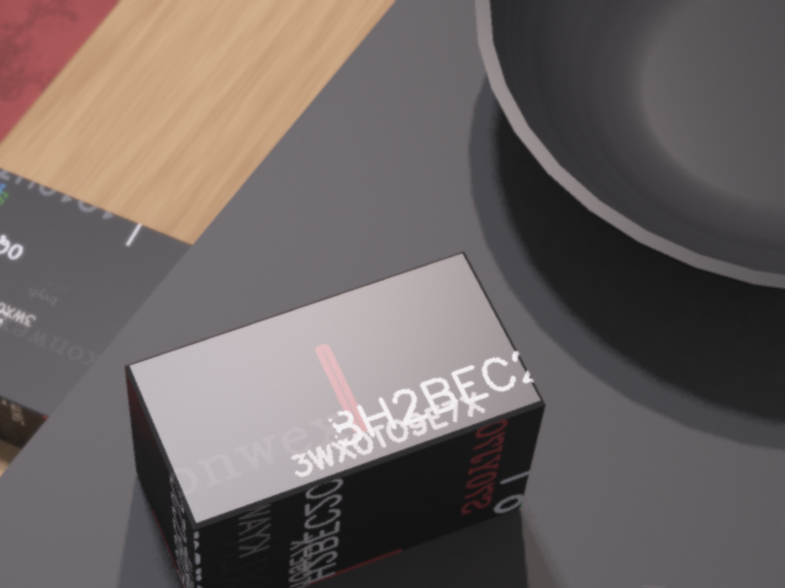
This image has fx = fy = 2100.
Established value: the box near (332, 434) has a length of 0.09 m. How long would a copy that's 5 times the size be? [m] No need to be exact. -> 0.45
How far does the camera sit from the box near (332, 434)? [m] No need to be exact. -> 0.43
